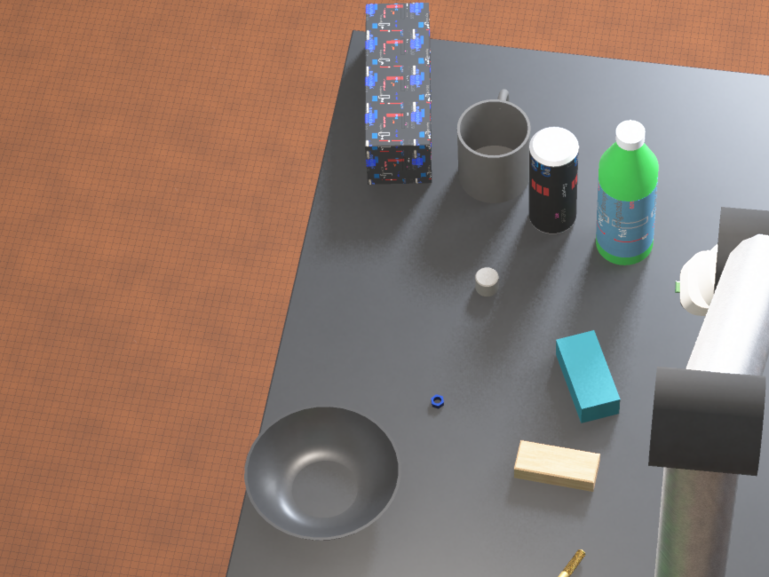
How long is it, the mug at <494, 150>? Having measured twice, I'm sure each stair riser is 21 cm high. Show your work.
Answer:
Distance from the camera ≈ 310.3 cm
Edges: (494, 99), (494, 202)
Span in pixels = 202 − 99 = 103 px
Focal length ≈ 2770 px
Real span = distance from the camera × span in pixels ÷ focal length = 310.3 × 103 ÷ 2770 = 11.5 cm
